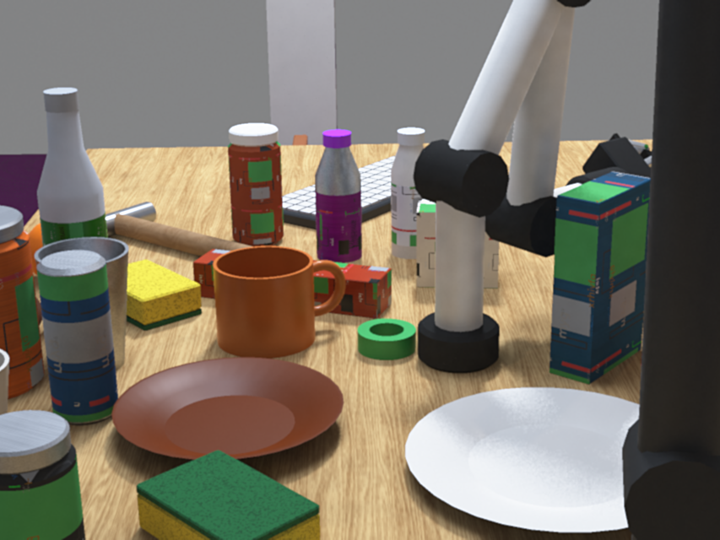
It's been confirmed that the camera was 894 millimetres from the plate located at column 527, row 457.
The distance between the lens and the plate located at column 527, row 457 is 894 millimetres.
